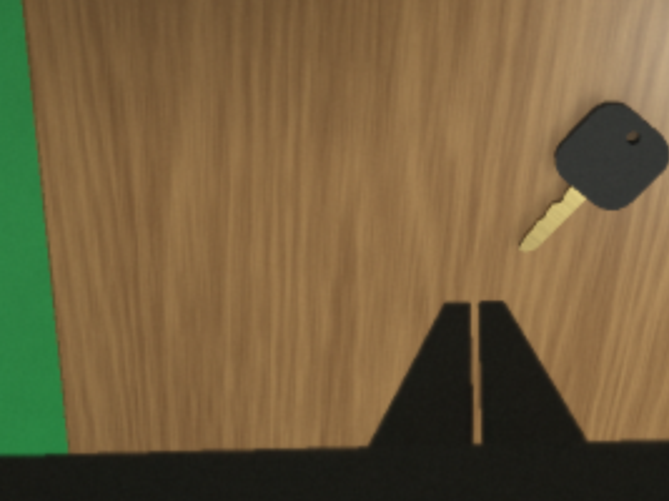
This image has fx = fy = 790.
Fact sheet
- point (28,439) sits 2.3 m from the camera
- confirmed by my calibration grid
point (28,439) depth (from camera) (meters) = 2.3
